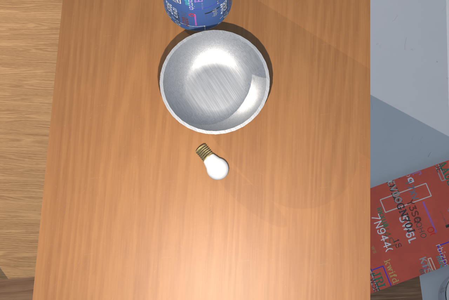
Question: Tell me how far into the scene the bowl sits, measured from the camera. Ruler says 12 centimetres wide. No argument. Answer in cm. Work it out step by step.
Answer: Physical size ≈ 12.0 cm (given)
Edges: (159, 82), (269, 82)
Size in the image = 269 - 159 = 110 px
Focal length ≈ 820 px
Distance = focal length * physical size / size in the image = 820 * 12.0 / 110 = 89.5 cm
